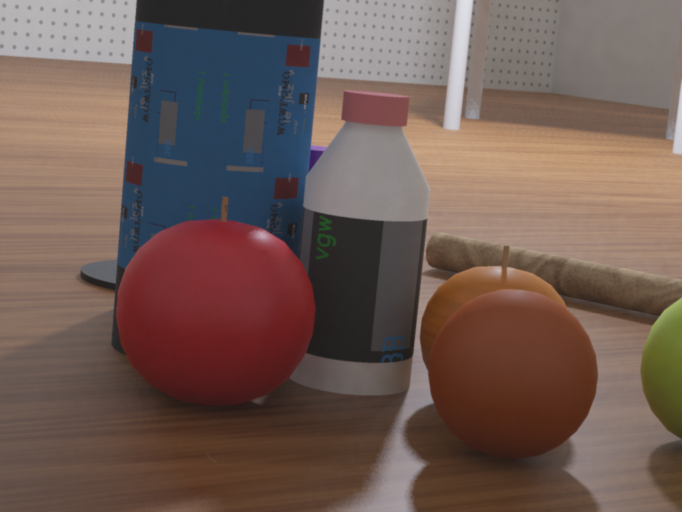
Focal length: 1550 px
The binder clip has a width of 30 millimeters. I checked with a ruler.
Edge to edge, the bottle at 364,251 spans 56 millimeters.
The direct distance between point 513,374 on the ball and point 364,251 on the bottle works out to 126 millimeters.
